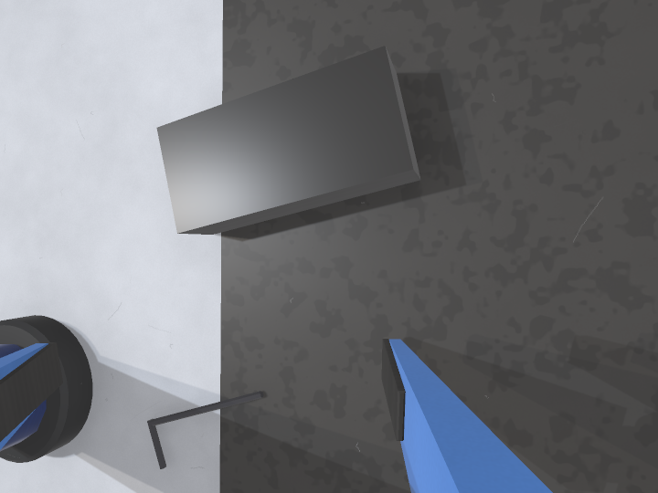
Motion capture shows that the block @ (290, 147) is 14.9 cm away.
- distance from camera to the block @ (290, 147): 14.9 cm
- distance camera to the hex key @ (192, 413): 18.5 cm
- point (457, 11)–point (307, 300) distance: 11.8 cm
